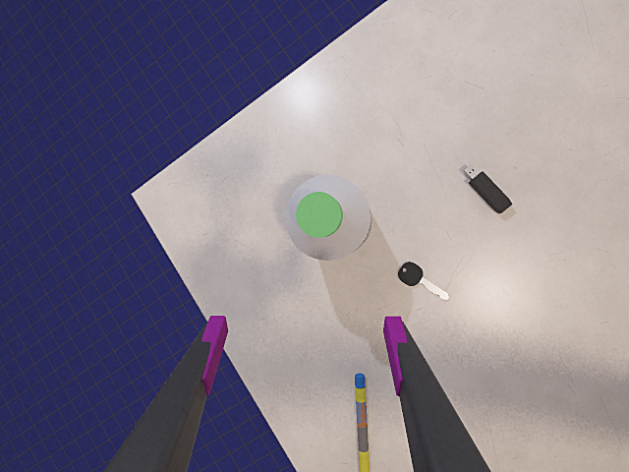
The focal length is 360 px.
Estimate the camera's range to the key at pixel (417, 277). Approx. 34.9 centimeters
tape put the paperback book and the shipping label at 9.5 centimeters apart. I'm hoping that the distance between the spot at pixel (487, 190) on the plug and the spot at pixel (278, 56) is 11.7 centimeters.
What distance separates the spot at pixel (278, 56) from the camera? Approx. 109.8 centimeters
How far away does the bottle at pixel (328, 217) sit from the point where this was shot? Approx. 23.2 centimeters
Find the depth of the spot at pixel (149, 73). Approx. 117.4 centimeters
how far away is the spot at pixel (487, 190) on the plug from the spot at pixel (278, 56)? Approx. 96.2 centimeters
